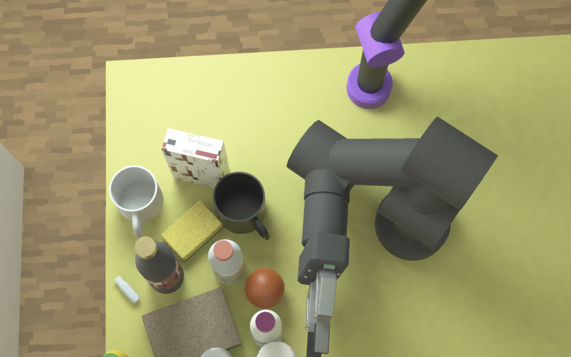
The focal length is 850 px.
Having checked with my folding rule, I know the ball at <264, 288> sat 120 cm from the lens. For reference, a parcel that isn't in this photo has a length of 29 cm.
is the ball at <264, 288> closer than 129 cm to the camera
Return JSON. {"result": true}
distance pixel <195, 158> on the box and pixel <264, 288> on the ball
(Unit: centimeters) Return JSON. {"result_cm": 21}
